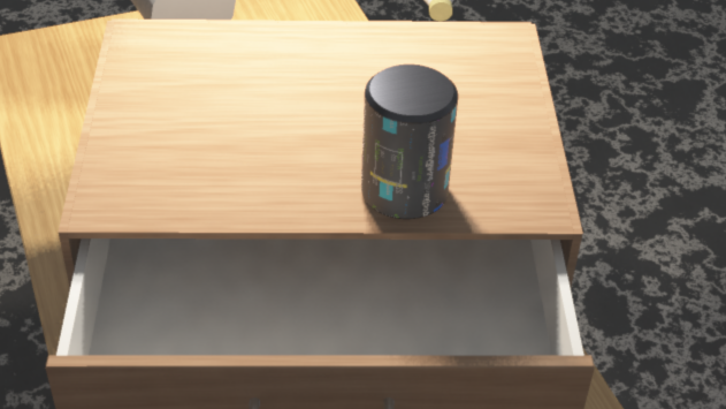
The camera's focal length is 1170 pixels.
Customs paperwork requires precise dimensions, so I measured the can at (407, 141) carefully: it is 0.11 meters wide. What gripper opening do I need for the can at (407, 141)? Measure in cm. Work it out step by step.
True size = 11.0 cm (as stated)
No estimate is needed, so the answer is 11.0 cm.
